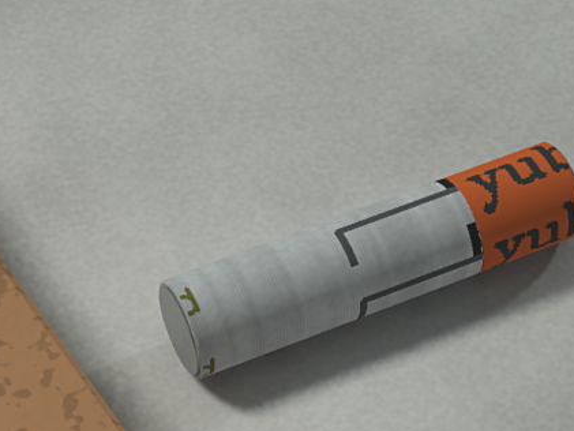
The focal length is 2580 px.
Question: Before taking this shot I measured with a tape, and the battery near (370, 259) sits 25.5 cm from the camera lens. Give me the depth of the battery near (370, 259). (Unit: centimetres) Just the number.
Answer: 25.5

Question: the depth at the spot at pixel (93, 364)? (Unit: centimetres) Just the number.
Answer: 25.9

